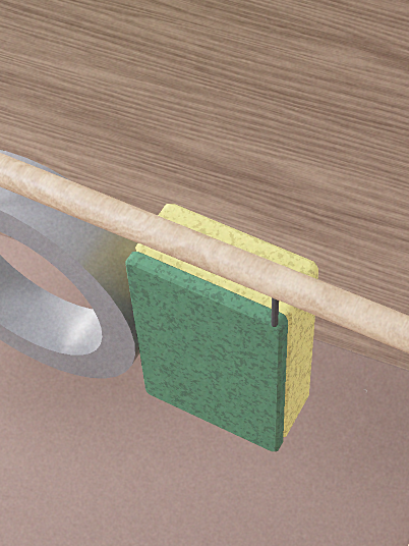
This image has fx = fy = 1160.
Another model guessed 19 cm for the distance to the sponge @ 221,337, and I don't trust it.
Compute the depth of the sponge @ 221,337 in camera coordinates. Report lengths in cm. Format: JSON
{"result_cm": 40}
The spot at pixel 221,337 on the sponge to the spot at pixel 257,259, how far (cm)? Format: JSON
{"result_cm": 5}
